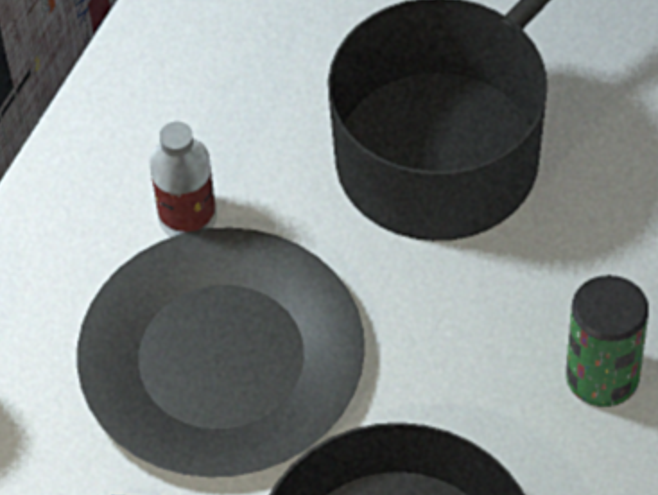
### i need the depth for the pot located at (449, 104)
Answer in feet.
About 7.9 ft from the camera.

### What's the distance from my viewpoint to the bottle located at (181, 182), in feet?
Estimated at 7.4 ft.

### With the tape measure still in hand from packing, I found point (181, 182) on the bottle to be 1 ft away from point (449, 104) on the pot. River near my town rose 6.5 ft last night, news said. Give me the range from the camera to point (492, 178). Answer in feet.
7.6 ft from the camera.

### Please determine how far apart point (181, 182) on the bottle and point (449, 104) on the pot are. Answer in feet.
Straight line: 1 ft.

